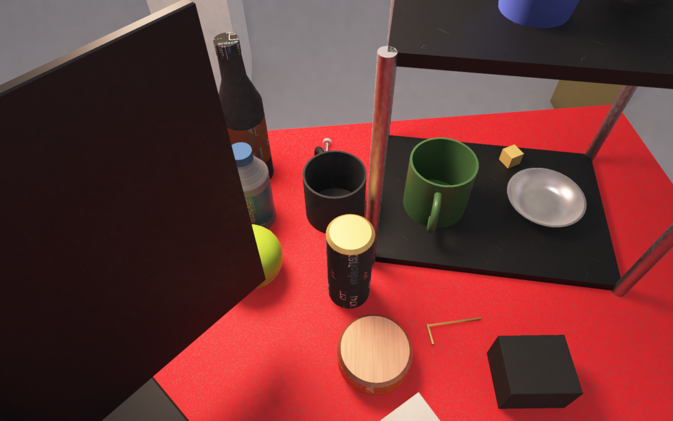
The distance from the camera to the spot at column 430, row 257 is 62.7 centimetres.
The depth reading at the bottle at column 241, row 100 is 60 centimetres.
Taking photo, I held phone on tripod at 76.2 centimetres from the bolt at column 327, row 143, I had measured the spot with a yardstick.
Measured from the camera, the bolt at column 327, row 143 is 76.2 centimetres away.
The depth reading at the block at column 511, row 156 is 70.7 centimetres.
